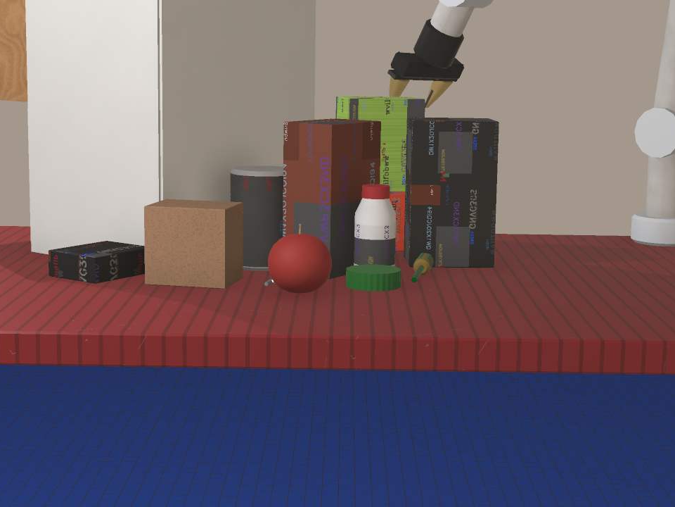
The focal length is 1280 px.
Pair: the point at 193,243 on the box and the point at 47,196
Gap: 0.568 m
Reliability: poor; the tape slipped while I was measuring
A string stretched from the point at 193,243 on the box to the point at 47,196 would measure 0.27 m.
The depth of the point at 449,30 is 1.816 m.
